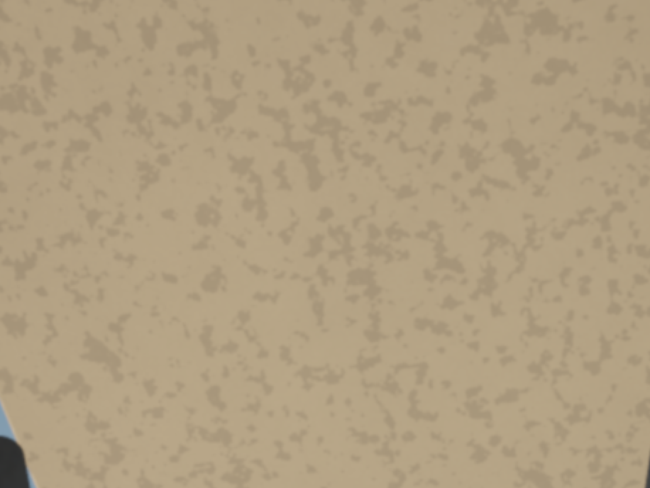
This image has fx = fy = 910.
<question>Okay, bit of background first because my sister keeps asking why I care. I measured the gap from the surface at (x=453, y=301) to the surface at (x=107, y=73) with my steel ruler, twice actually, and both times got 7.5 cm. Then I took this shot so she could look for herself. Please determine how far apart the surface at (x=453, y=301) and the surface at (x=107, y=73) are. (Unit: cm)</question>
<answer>7.5</answer>
